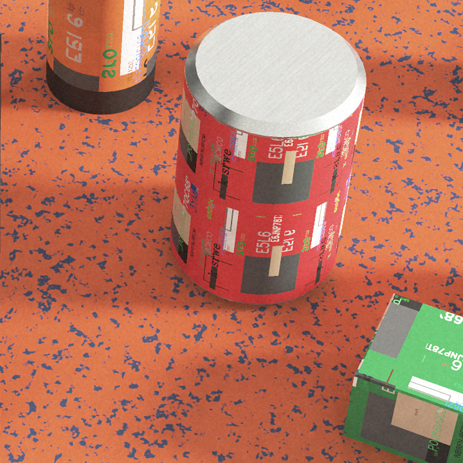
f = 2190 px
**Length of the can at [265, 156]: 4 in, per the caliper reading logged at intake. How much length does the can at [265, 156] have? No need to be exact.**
4 in

